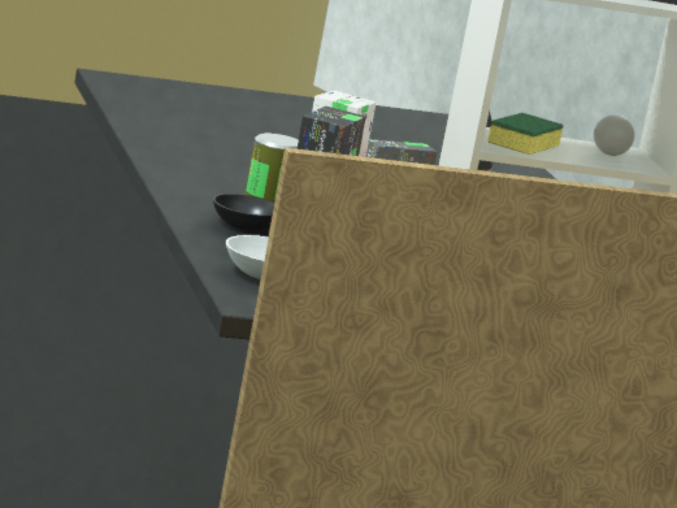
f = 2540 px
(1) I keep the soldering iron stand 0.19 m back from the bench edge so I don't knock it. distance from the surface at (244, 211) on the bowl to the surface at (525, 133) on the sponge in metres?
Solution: 0.52
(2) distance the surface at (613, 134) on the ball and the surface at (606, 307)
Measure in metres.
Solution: 0.38
